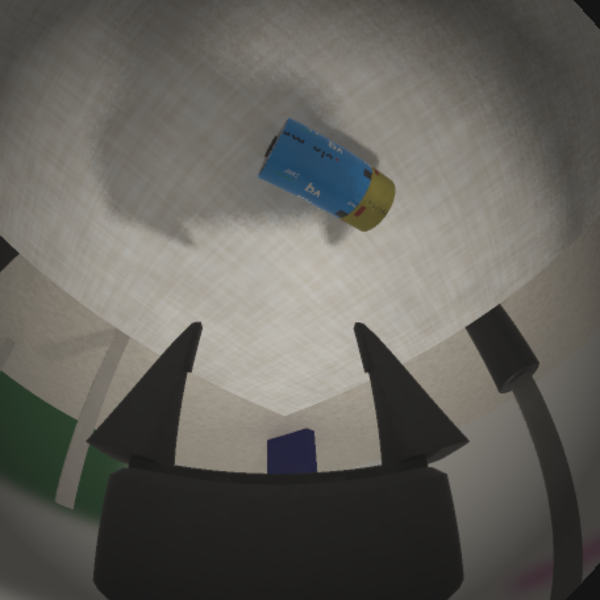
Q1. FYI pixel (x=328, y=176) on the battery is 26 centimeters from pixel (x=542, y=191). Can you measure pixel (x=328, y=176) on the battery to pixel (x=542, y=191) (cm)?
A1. 26 centimetres

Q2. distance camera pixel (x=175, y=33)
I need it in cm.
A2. 9.1 centimetres

